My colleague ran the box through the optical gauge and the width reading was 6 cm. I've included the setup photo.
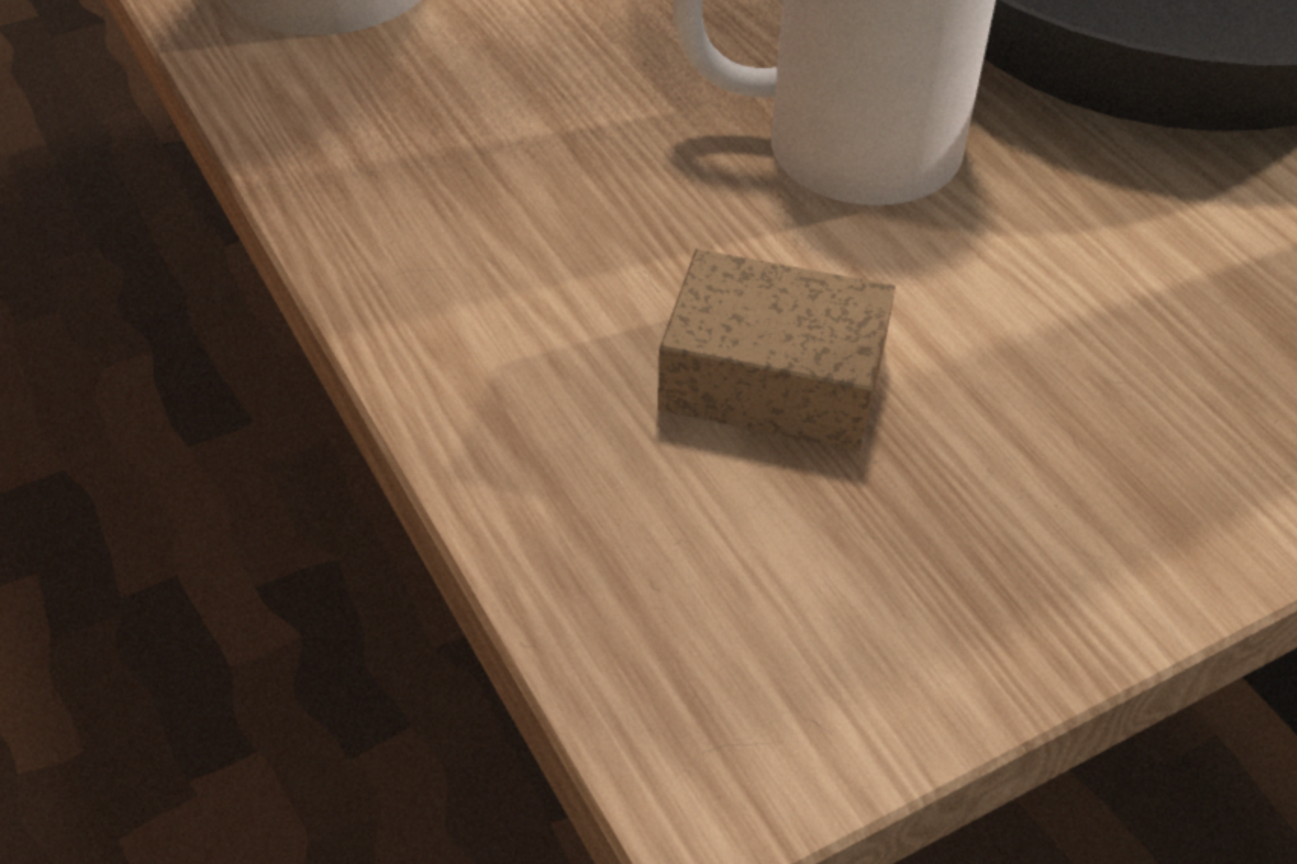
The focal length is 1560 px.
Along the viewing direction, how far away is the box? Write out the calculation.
Real size ≈ 6.0 cm (given)
Edges: (666, 326), (879, 368)
Apparent size = √((879 - 666)² + (368 - 326)²) = 217 px
Distance = focal length · real size / apparent size = 1560 · 6.0 / 217 = 43.1 cm
